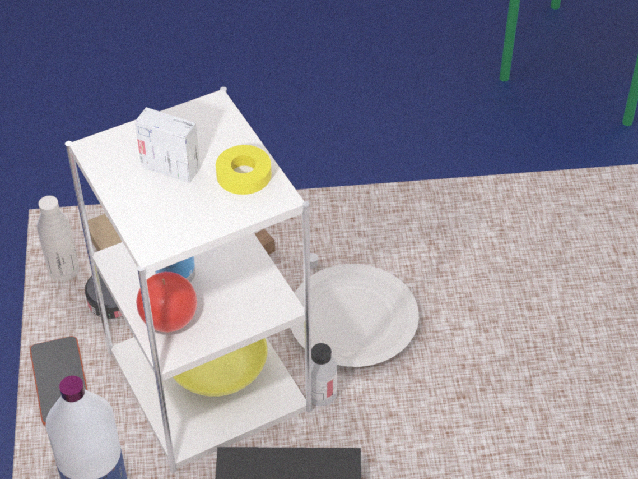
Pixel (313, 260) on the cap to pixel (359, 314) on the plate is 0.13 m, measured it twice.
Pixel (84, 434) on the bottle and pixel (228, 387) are 0.37 m apart.
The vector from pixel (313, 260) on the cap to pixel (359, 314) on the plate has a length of 0.13 m.
